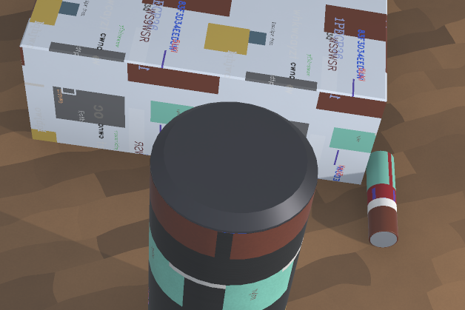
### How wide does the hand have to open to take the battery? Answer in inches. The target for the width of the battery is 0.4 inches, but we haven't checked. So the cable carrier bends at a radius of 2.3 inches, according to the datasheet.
0.5

